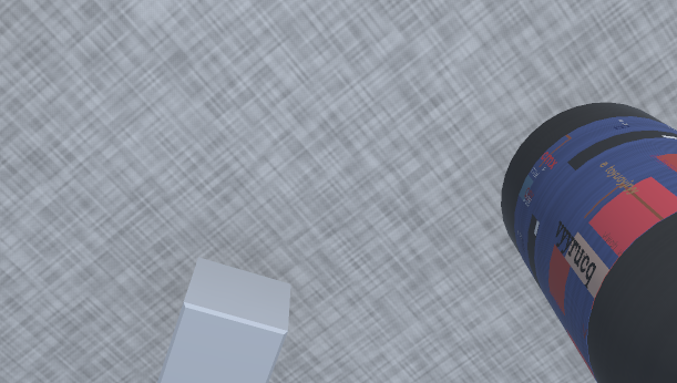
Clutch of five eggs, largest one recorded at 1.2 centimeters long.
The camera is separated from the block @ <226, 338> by 18.7 centimeters.
